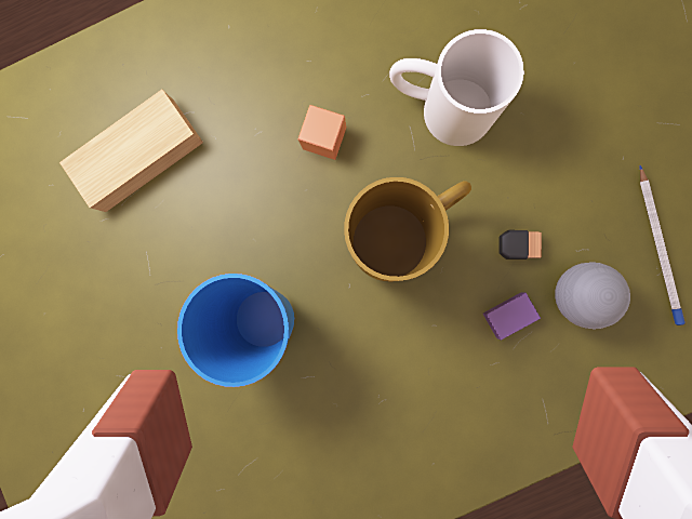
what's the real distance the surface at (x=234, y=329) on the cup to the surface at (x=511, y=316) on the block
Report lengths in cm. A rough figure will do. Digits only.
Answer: 25
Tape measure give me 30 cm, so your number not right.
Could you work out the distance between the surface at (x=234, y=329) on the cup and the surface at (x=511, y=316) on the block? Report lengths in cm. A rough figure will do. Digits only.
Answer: 30
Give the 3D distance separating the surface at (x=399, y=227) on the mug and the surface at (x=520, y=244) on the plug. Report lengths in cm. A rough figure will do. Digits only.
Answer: 13
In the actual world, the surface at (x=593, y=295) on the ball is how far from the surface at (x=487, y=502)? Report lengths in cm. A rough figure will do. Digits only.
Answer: 25
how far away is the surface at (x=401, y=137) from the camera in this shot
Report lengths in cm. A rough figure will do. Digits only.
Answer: 52
